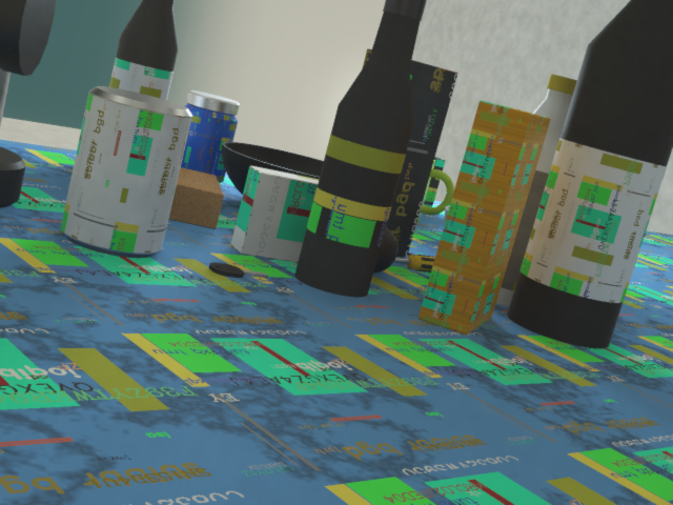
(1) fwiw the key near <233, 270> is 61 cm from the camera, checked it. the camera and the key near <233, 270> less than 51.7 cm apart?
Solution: Nope.
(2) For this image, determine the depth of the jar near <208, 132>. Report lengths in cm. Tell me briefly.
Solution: 90.1 cm from the camera.
